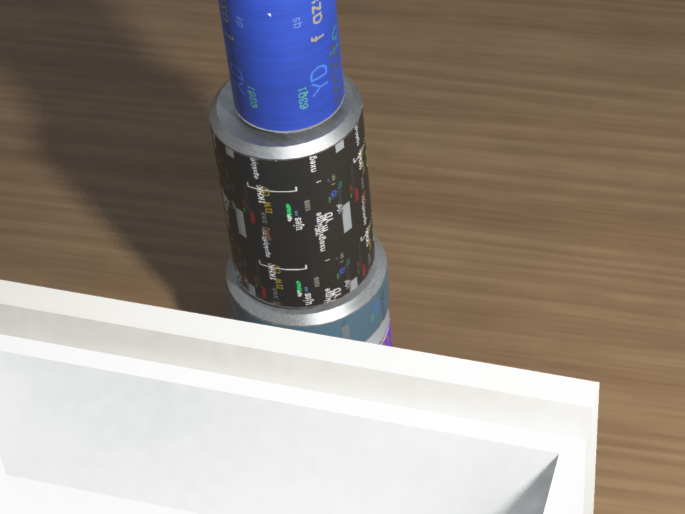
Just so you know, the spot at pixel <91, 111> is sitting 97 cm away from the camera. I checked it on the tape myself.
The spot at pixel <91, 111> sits 97 cm from the camera.
